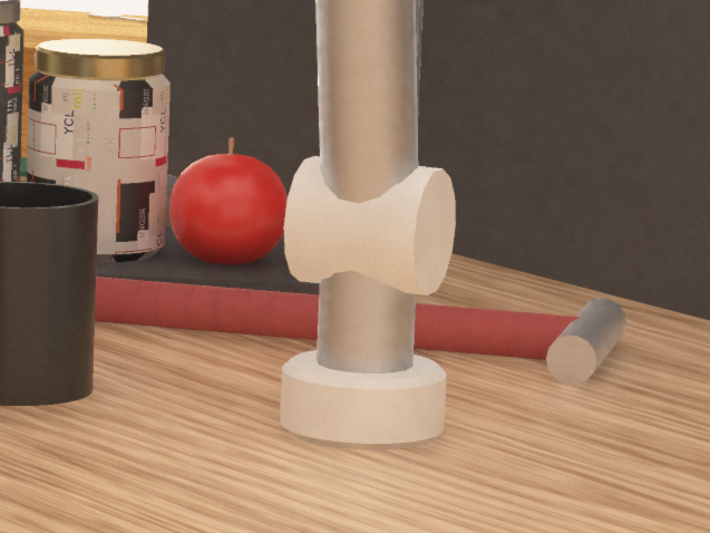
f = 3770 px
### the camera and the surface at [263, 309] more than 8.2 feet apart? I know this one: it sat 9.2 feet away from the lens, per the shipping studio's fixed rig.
yep

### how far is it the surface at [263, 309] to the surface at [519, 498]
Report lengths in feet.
approximately 1.6 feet

